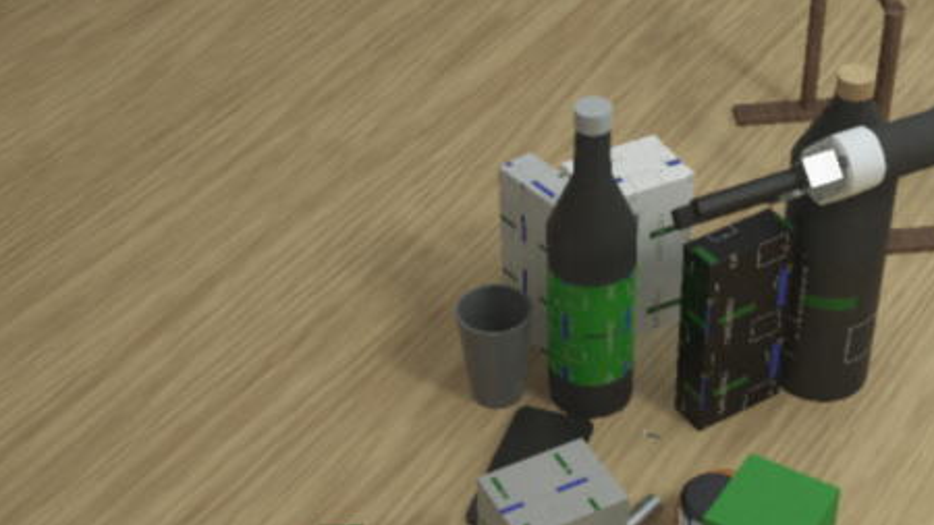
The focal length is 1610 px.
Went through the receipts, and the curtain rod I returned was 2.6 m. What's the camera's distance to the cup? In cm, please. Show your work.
Actual size ≈ 10.9 cm
Edges: (493, 285), (493, 407)
Size in the image = 407 - 285 = 122 px
Depth = focal length × actual size / size in the image = 1610 × 10.9 / 122 = 143.8 cm
